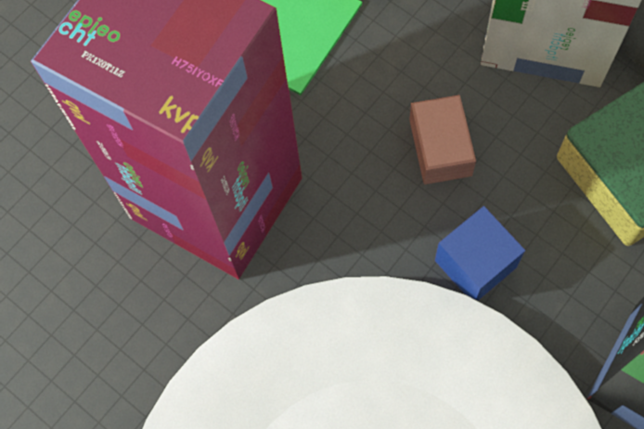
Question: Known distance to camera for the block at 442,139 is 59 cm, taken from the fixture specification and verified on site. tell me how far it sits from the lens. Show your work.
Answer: Distance = 59.0 cm (given)
So the depth is 59.0 cm.
